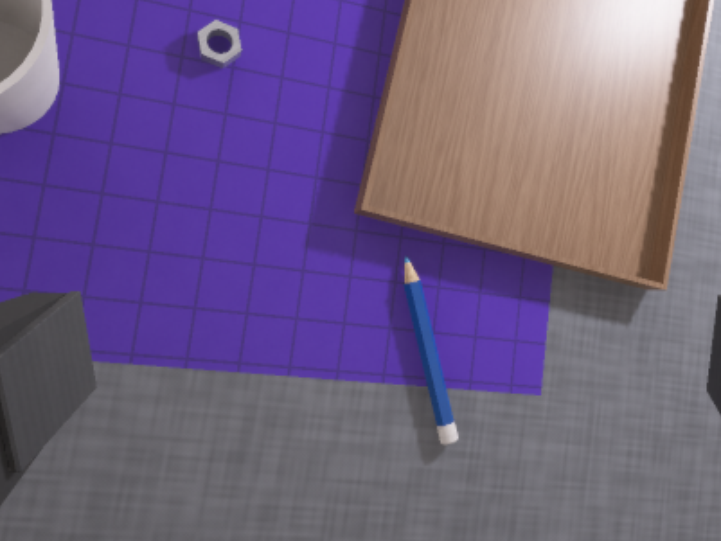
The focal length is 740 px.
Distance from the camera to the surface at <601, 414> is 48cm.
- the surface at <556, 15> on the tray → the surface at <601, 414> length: 27cm.
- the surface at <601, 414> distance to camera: 48cm.
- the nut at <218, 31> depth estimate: 42.8cm.
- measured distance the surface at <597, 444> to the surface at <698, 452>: 8cm.
